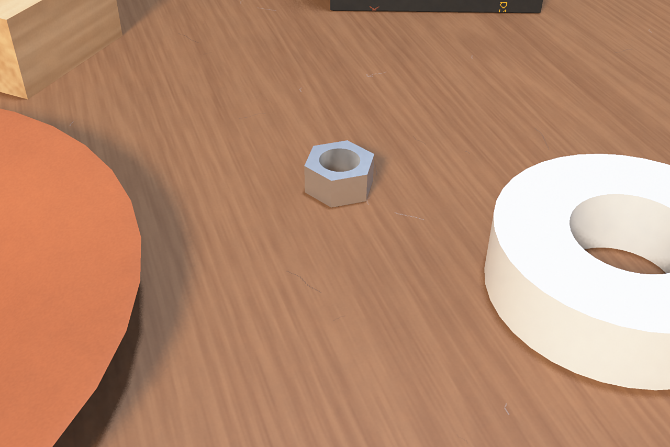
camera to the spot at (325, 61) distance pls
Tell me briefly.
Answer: 31.2 cm.
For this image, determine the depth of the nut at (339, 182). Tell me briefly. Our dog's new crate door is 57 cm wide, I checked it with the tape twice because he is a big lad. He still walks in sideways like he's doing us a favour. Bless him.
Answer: Around 23.4 cm.
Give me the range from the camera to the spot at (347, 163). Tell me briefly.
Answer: About 24.9 cm.
